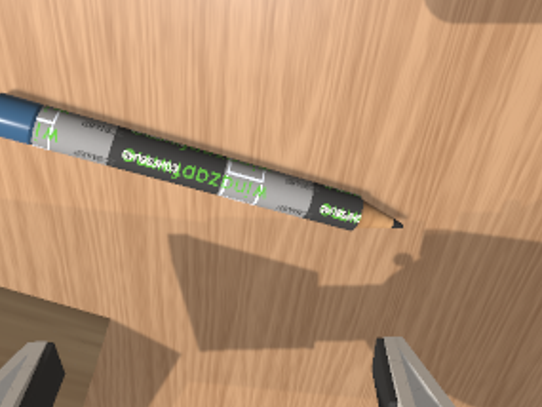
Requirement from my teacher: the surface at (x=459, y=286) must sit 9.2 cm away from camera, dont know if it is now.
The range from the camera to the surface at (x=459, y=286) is 18.4 cm.
